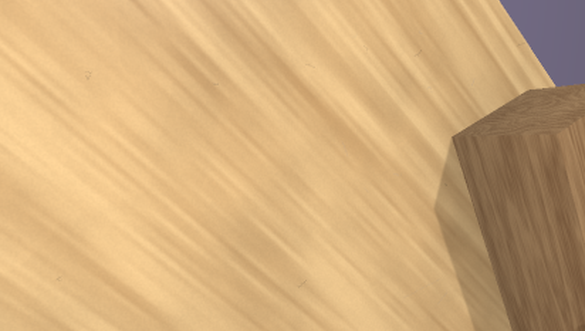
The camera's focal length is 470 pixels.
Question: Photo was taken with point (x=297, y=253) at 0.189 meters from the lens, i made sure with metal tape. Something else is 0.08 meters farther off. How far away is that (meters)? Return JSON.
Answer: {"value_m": 0.269}

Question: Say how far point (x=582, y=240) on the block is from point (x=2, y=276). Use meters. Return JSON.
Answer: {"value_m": 0.21}

